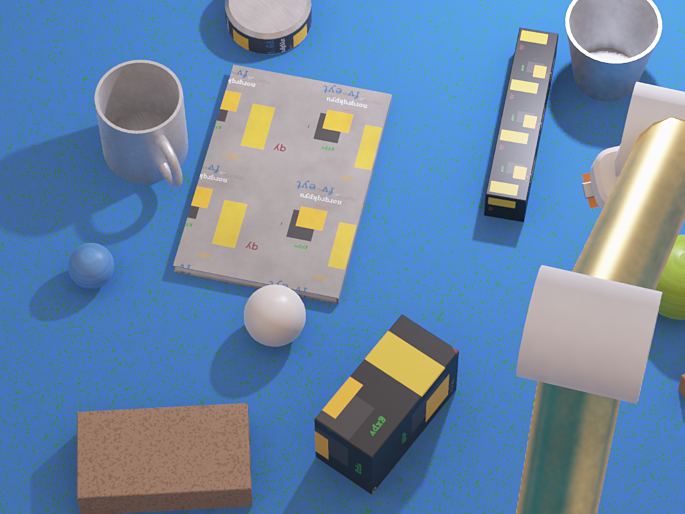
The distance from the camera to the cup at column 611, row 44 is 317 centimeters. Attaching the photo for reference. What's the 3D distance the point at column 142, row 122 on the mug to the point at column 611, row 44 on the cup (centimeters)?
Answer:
around 59 centimeters
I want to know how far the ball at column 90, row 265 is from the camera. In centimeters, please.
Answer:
around 297 centimeters
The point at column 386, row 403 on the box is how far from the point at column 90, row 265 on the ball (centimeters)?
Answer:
around 40 centimeters
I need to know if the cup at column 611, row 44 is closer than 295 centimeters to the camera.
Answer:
no
